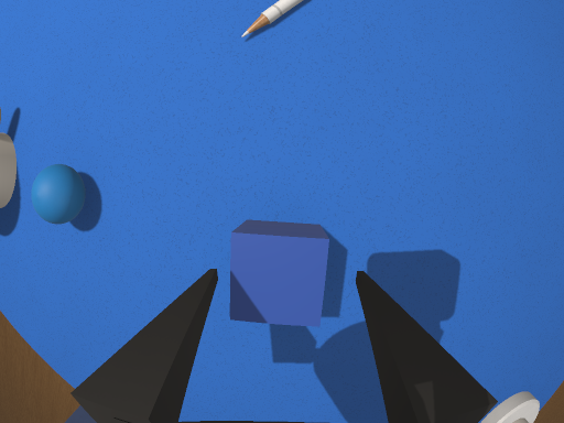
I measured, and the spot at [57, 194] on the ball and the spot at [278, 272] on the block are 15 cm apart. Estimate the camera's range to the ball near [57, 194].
The camera is 14 cm from the ball near [57, 194].

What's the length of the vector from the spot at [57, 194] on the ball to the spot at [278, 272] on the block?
It comes to 15 cm.

